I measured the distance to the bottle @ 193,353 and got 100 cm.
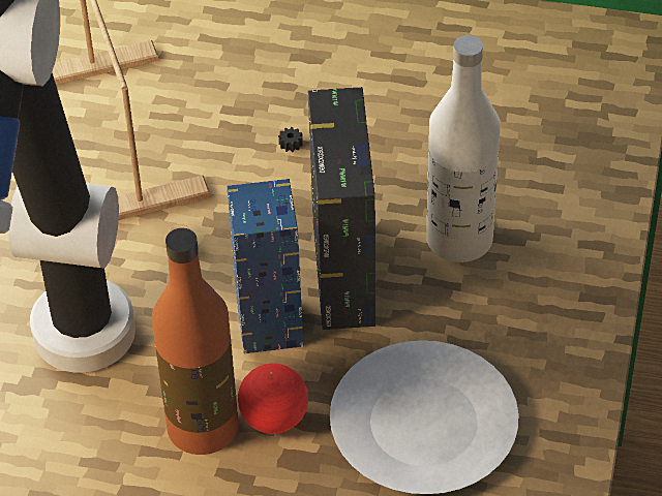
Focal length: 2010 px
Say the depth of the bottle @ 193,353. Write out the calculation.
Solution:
Distance = 100.0 cm (as stated)
No estimate is needed, so the answer is 100.0 cm.
